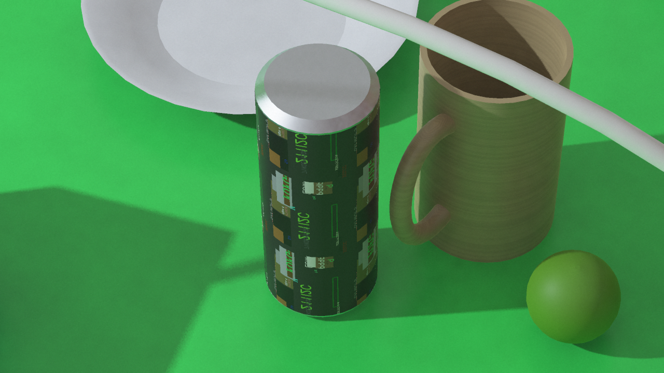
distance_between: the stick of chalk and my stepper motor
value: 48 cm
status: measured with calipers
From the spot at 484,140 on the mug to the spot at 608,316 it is 10 cm.
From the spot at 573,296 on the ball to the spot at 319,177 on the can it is 13 cm.
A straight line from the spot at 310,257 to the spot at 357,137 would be 8 cm long.
